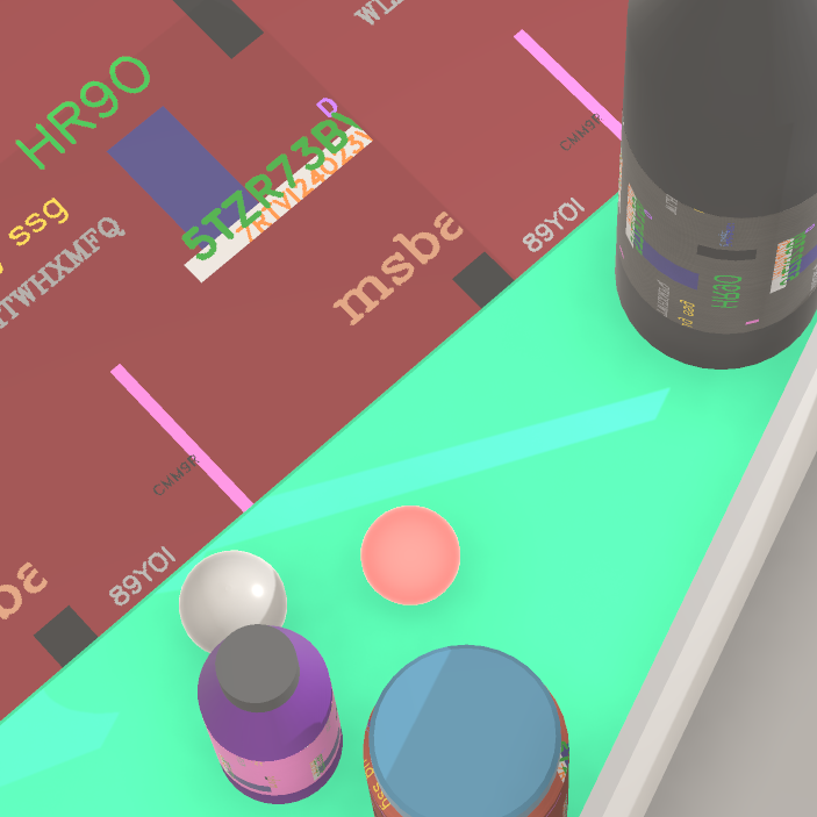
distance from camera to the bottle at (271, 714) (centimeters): 120.1
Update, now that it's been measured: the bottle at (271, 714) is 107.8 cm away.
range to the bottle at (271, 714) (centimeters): 107.8
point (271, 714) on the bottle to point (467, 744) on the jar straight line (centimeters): 6.7
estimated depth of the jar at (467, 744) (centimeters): 106.7
